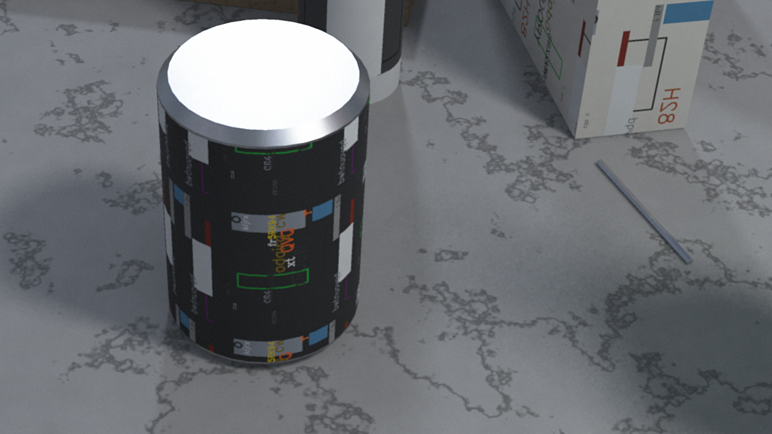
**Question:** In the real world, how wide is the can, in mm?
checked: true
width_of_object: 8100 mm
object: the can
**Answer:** Roughly 71 mm. The 8100 mm figure must have the wrong number or unit.

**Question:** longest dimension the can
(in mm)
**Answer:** 126 mm.

